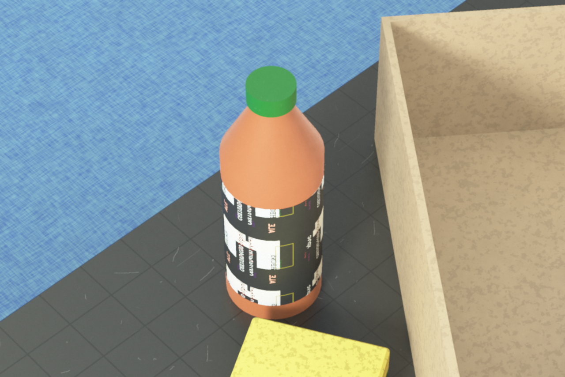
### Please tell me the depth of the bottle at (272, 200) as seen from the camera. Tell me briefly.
Approximately 965 millimeters.

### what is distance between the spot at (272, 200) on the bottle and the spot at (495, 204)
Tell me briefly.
~217 millimeters

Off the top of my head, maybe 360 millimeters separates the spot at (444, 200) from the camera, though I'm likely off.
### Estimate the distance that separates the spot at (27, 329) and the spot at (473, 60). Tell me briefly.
Approximately 354 millimeters.

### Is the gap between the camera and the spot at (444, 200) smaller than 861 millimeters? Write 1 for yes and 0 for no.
0

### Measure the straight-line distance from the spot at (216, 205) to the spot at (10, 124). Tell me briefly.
roughly 1013 millimeters

